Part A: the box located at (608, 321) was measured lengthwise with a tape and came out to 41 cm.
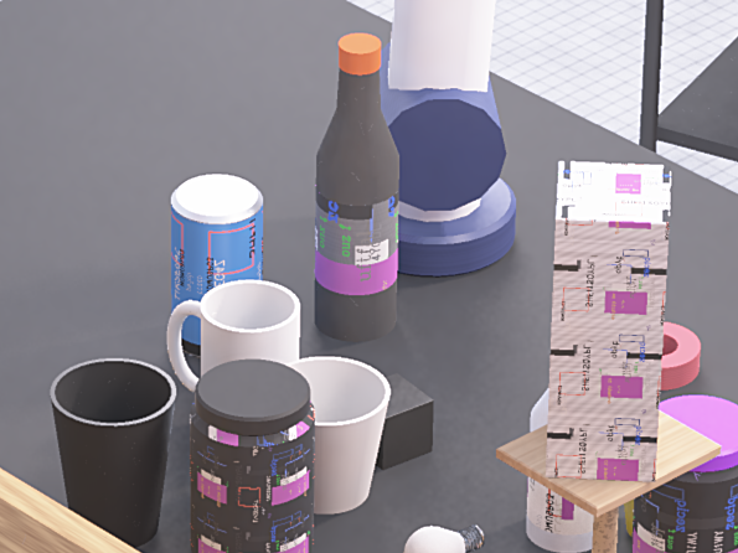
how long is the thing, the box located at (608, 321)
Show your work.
Real size = 41.0 cm (given)
Answer: 41.0 cm
